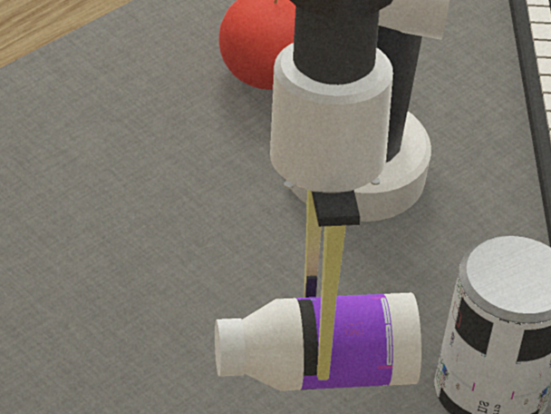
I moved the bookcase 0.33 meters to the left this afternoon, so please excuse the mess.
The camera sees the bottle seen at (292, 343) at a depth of 1.48 meters.
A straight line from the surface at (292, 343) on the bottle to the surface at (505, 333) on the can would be 0.28 meters long.
